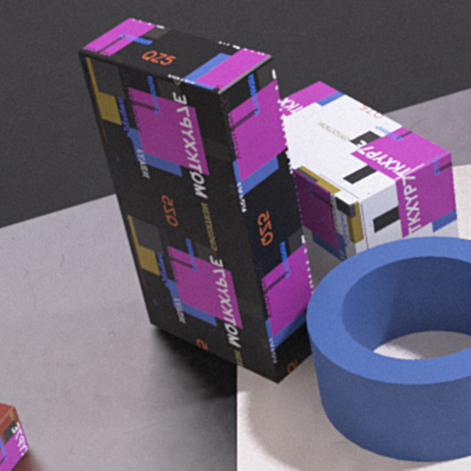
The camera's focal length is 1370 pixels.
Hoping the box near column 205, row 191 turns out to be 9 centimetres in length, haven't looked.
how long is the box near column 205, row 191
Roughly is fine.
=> 18 centimetres
